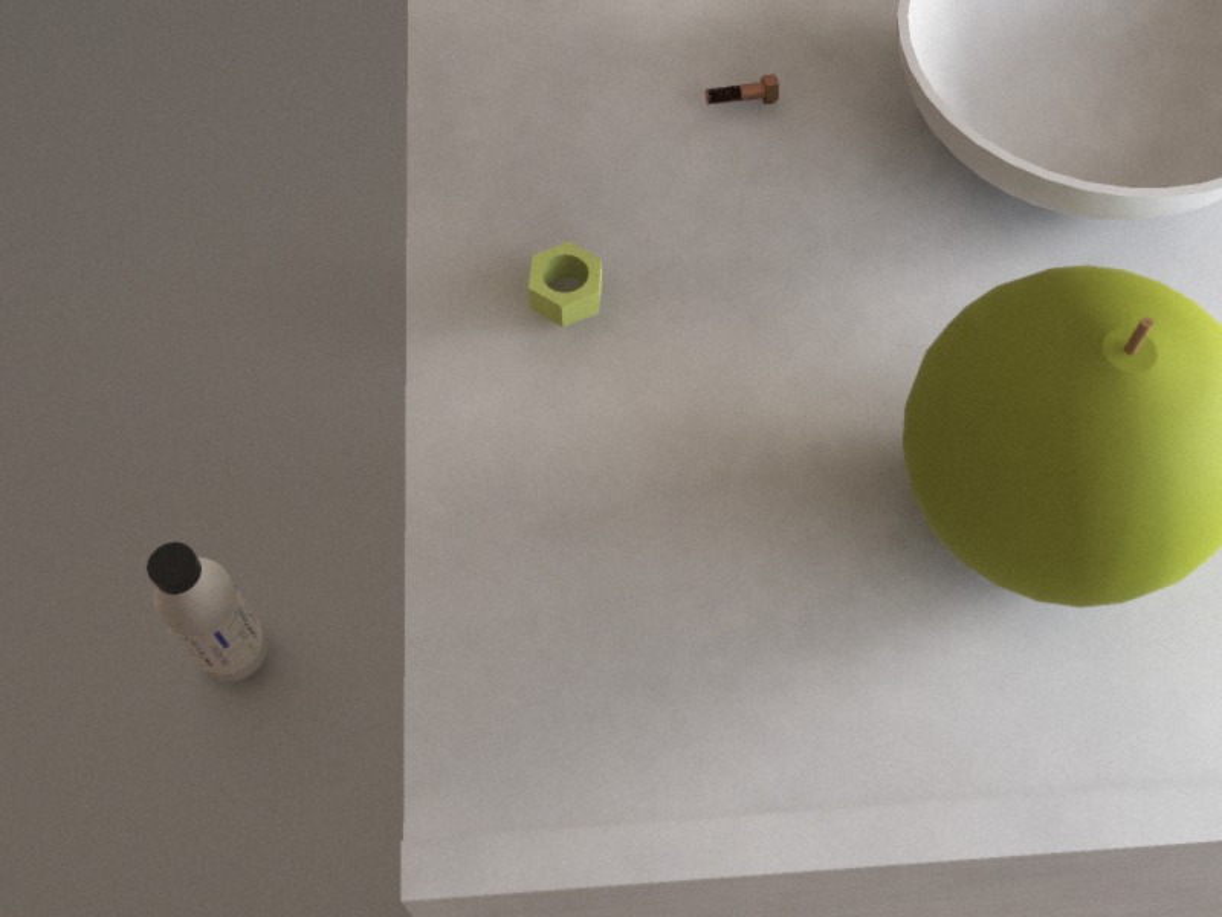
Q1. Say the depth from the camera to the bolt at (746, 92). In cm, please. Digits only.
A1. 40

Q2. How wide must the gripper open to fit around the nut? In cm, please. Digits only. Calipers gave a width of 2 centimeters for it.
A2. 2

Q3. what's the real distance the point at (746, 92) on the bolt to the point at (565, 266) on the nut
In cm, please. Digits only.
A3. 9

